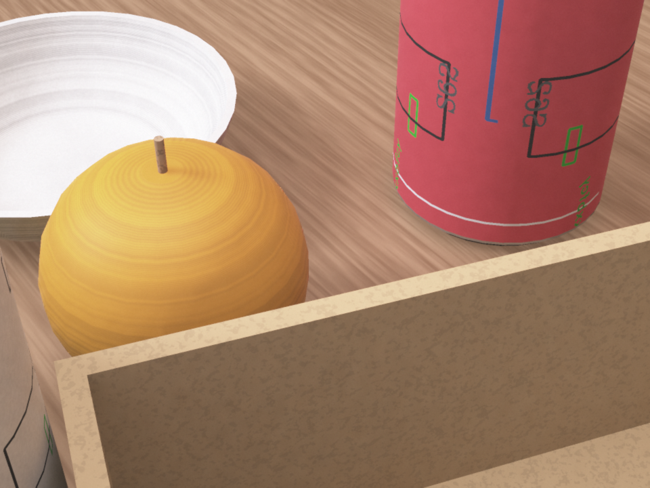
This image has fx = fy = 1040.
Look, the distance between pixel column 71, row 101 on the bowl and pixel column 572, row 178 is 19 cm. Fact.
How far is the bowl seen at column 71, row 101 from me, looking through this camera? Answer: 39 cm
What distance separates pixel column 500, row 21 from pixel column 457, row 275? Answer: 9 cm
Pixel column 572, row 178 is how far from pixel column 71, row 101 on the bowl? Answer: 19 cm
